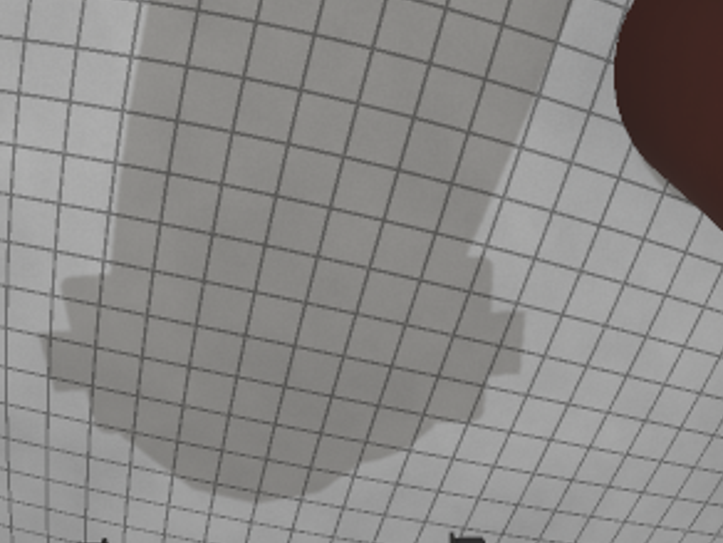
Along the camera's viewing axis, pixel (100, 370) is 21 centimetres out.
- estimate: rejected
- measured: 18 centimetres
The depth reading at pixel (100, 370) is 18 centimetres.
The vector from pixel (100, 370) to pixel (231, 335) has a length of 4 centimetres.
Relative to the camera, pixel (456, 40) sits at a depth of 15 centimetres.
